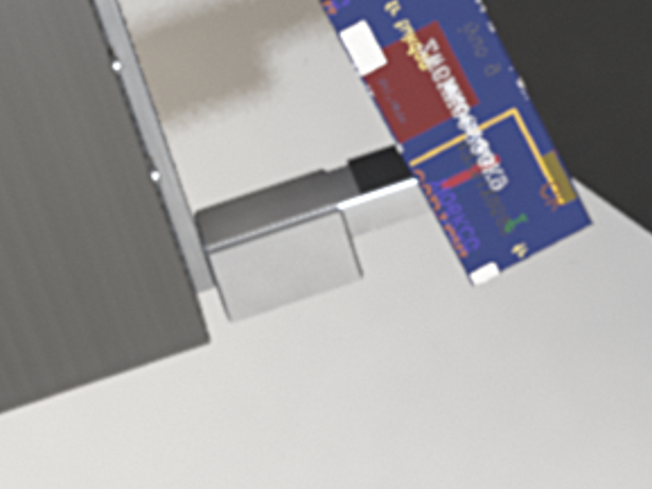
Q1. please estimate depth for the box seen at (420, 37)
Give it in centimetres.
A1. roughly 75.3 cm

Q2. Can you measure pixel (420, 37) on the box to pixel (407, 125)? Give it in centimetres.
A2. roughly 2.4 cm

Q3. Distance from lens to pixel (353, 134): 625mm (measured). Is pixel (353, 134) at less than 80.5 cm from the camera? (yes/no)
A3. yes

